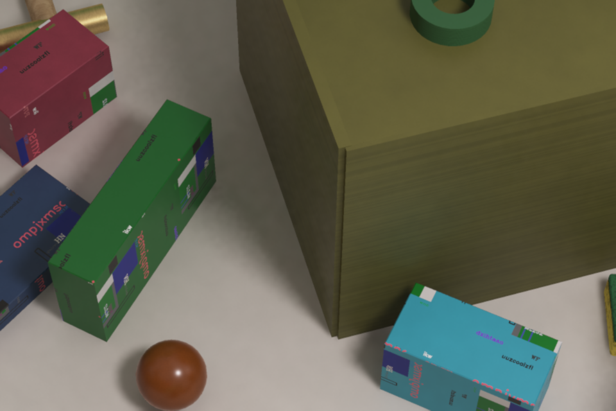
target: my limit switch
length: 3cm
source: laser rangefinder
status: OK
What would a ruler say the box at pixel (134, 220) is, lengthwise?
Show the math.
Depth ≈ 126.2 cm
Edges: (64, 321), (204, 115)
Apparent size = √((204 − 64)² + (321 − 115)²) = 249 px
Focal length ≈ 1510 px
Physical size = depth × apparent size / focal length = 126.2 × 249 / 1510 = 20.8 cm
